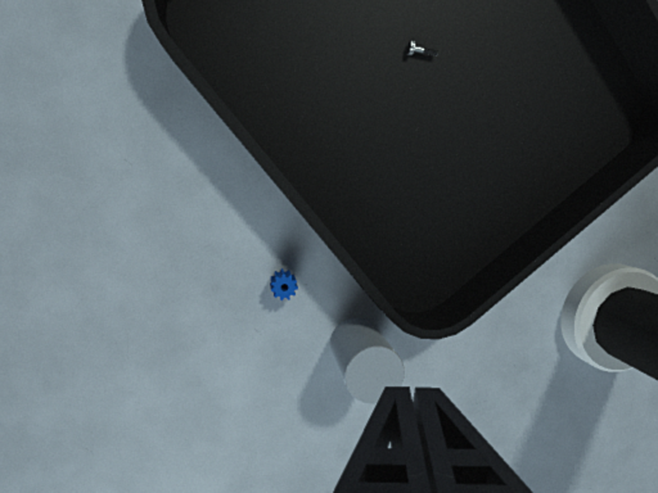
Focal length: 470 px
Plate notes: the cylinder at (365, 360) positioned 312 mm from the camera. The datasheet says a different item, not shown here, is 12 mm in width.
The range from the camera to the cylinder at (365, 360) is 312 mm.
